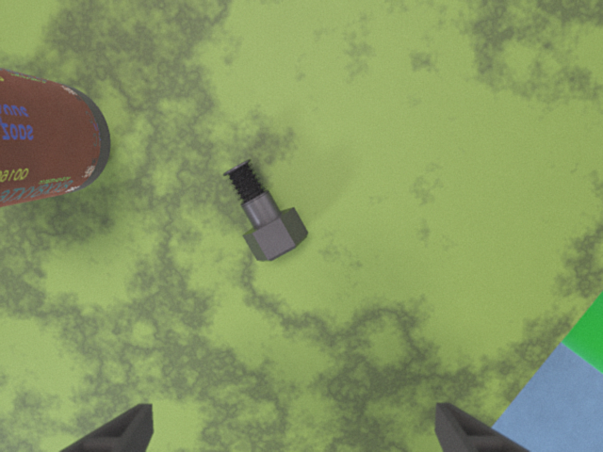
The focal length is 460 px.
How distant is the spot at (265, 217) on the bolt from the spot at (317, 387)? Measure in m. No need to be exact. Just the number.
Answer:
0.13
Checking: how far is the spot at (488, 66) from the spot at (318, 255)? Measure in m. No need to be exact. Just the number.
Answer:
0.15
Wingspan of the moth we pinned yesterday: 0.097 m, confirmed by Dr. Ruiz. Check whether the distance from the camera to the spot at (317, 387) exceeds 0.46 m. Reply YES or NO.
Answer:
NO
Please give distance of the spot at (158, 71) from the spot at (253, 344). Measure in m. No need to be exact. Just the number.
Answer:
0.18
